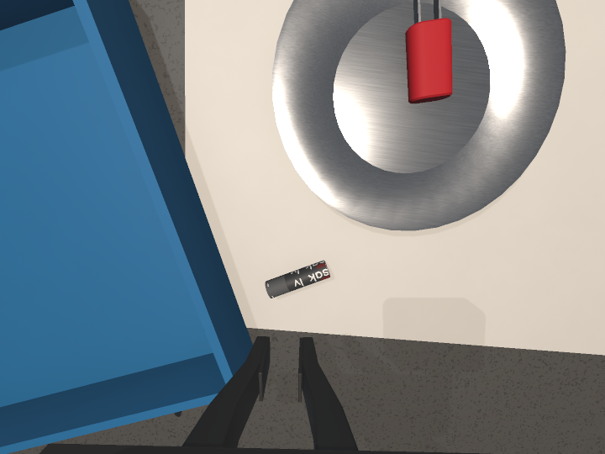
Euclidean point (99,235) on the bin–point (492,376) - 35.3cm
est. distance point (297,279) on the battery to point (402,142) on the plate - 12.7cm
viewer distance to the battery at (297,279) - 20.2cm
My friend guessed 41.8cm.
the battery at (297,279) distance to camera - 20.2cm
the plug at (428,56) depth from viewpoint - 16.4cm
